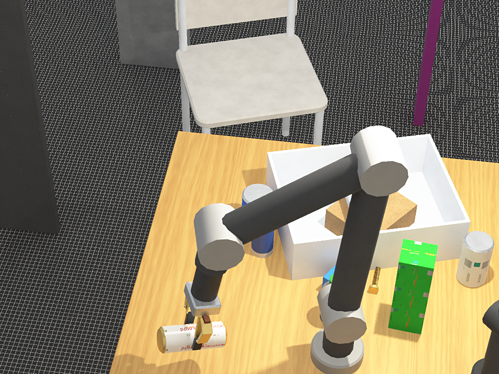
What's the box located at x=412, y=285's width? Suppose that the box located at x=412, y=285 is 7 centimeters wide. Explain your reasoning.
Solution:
Physical span = 7.0 cm, as given
There's nothing to calculate: the width is 7.0 cm.
